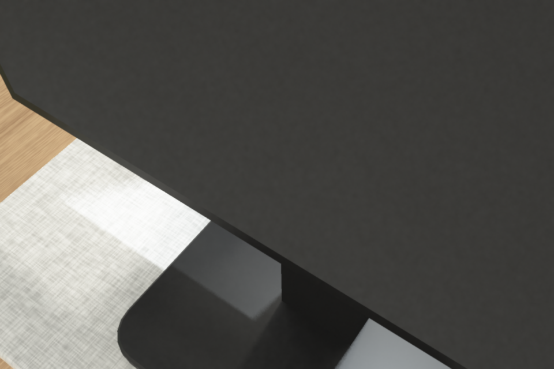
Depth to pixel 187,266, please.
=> 43 cm.
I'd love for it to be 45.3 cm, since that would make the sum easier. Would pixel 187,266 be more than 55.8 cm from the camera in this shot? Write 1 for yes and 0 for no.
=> 0
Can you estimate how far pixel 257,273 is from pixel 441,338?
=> 16.2 cm.
